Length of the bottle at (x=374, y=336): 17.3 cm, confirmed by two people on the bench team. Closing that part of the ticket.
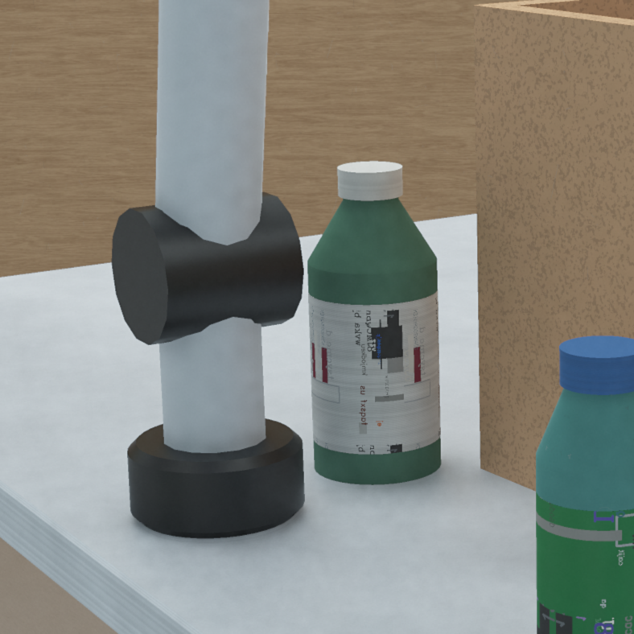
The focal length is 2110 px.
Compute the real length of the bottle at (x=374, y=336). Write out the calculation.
Physical size ≈ 17.3 cm (as stated)
There's nothing to calculate: the length is 17.3 cm.
